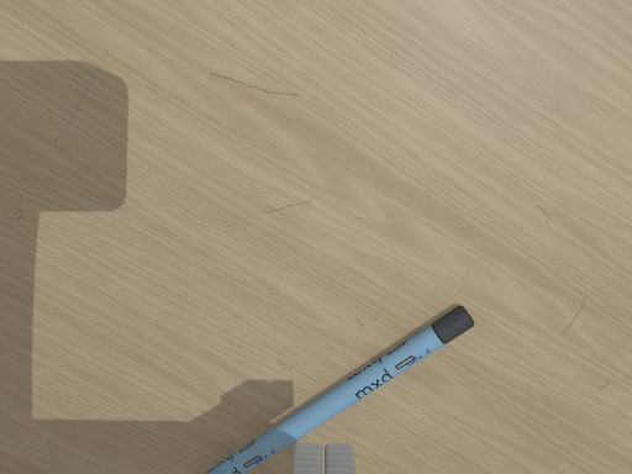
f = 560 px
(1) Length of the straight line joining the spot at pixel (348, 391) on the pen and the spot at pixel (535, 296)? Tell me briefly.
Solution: roughly 8.6 cm
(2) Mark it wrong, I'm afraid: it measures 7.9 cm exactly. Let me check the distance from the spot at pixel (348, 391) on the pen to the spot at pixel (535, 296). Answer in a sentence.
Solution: The stated value is 7.9 cm.
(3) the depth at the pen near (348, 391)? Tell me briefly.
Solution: 21.3 cm from the camera.
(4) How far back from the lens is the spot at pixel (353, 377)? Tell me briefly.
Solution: 21.5 cm.
